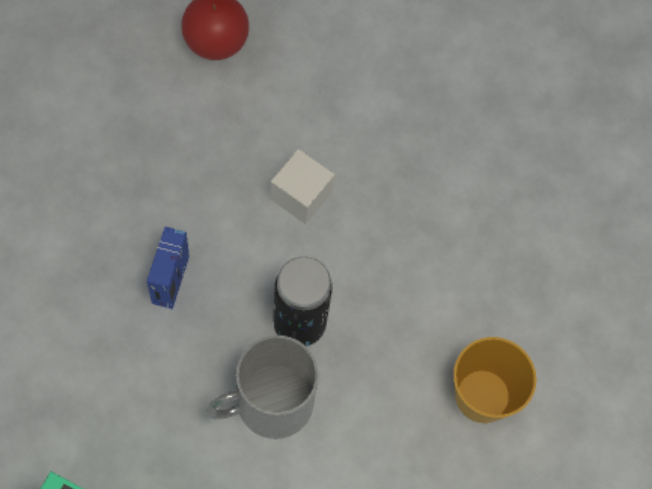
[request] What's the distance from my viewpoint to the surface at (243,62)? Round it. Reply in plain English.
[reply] 1.6 meters or so.
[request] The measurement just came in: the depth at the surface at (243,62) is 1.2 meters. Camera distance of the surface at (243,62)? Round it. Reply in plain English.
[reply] 1.2 meters from the camera.
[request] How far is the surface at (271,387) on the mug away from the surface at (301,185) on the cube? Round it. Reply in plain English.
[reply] I get 0.2 meters.
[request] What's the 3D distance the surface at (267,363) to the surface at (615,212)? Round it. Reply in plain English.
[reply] I get 0.3 meters.
